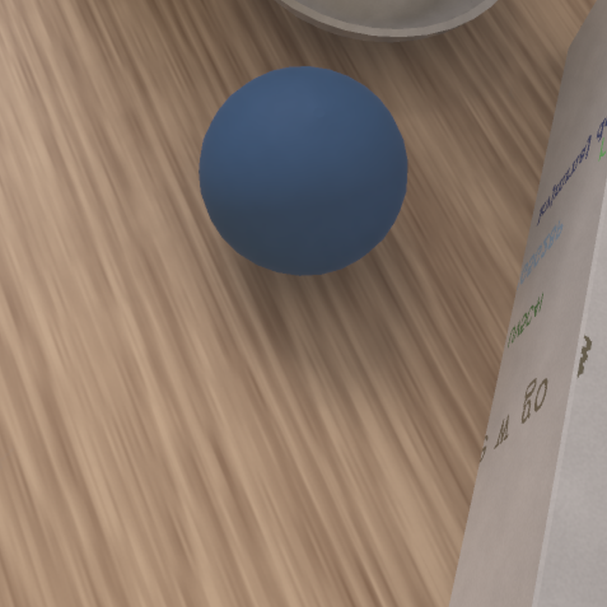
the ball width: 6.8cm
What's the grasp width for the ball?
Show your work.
Physical size = 6.8 cm (from the question)
There's nothing to calculate: the width is 6.8 cm.
